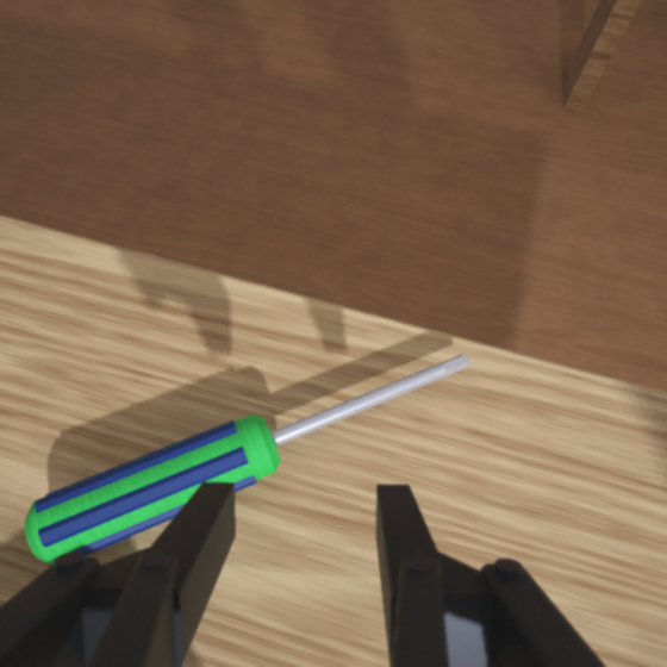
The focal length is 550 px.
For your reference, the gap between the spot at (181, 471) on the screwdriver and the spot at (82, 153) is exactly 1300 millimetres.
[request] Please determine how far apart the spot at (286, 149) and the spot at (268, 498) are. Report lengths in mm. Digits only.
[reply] 1202
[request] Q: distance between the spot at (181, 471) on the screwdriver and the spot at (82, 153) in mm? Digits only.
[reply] 1300
